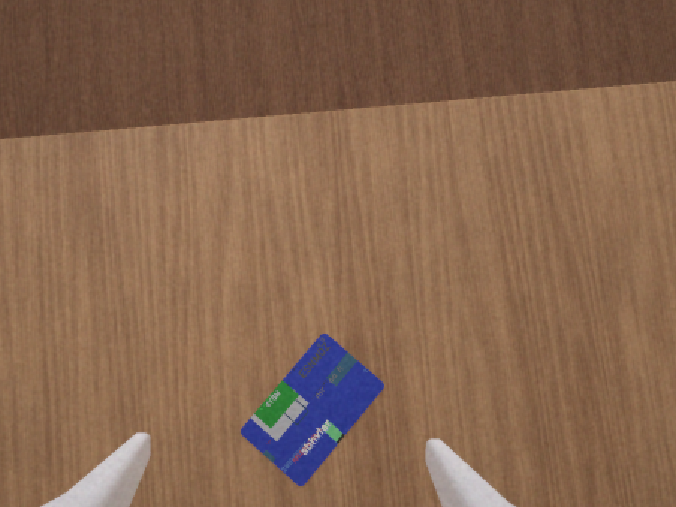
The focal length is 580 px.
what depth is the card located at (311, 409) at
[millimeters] 382 millimeters
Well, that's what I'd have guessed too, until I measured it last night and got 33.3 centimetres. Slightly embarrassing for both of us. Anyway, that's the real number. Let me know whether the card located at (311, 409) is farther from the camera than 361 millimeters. no
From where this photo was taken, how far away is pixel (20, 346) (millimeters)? 326 millimeters
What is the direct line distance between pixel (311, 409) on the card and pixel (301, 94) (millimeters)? 671 millimeters
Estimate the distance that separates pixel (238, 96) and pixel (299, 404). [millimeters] 675 millimeters
